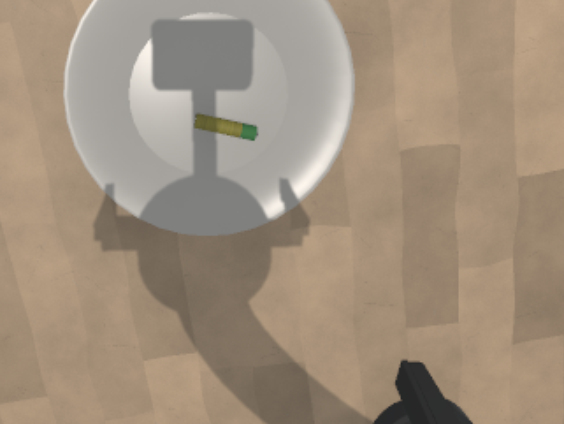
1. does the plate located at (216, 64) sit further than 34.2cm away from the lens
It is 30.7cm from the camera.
No.
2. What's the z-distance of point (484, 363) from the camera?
The camera is separated from point (484, 363) by 41.1cm.
